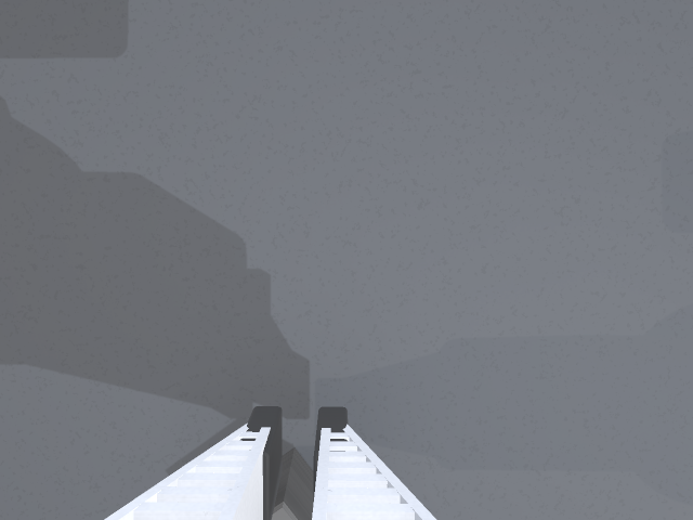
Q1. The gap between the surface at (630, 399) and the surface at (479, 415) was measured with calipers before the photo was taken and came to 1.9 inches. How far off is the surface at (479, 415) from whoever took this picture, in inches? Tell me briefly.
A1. 5.9 inches.

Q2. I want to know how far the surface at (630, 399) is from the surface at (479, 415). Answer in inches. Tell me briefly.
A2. It comes to 1.9 inches.

